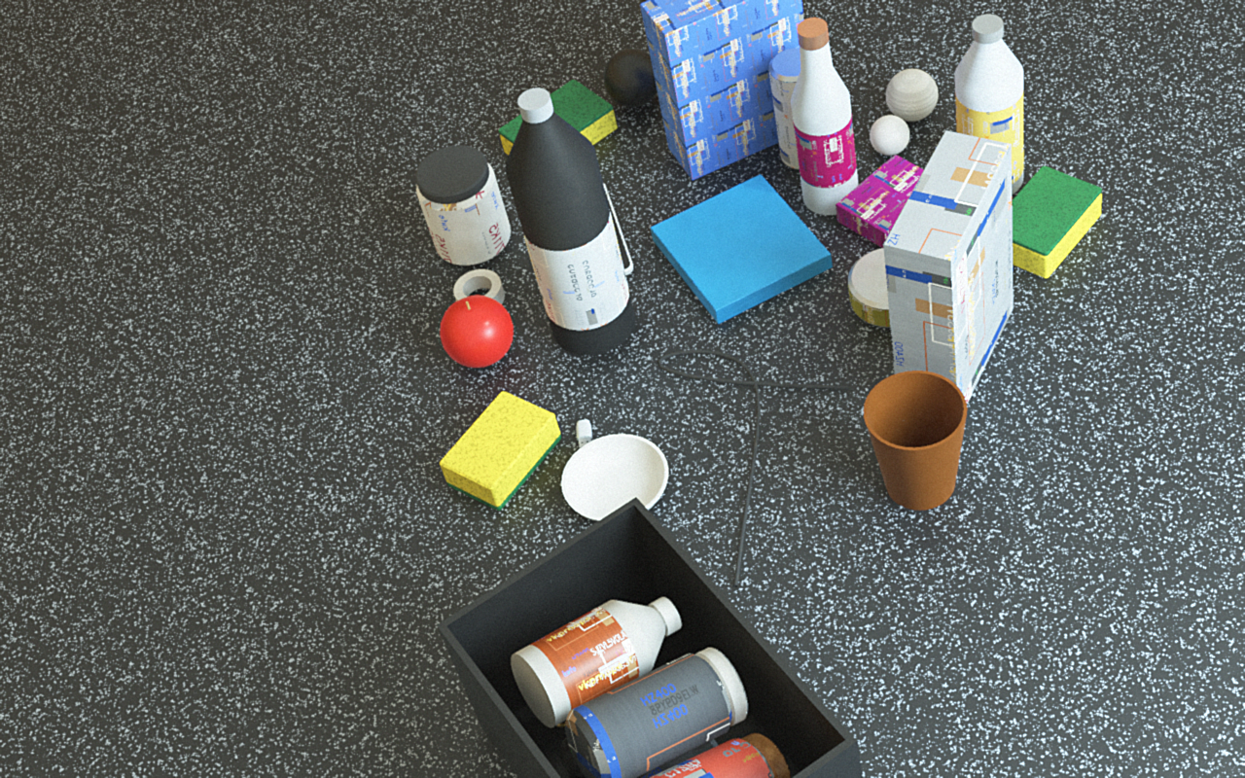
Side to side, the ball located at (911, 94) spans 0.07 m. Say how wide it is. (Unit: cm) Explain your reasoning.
Physical span = 7.0 cm (as stated)
Answer: 7.0 cm
